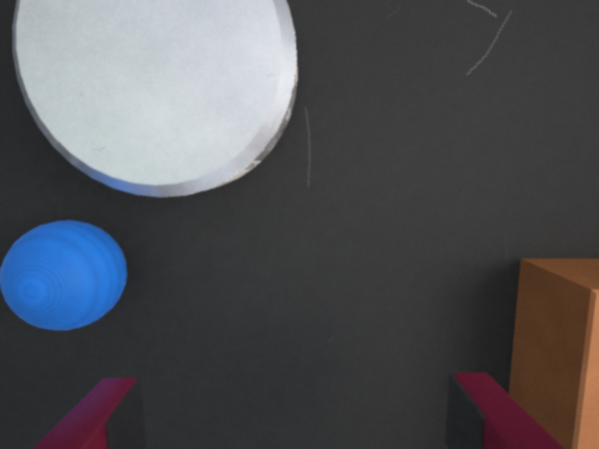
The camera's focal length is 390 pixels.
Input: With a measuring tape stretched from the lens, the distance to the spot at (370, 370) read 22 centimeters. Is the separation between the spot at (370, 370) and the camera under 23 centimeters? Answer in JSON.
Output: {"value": true}
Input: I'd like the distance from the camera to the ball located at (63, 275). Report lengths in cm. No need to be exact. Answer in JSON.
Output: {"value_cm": 16}
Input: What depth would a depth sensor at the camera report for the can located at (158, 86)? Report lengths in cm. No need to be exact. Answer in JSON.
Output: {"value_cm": 15}
